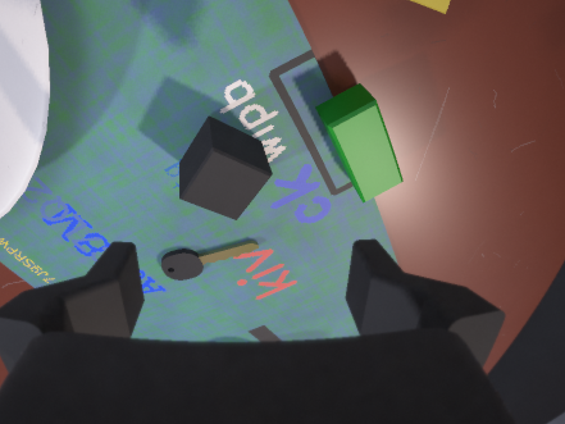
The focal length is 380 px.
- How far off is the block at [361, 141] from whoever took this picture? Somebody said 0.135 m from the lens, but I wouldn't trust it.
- 0.158 m
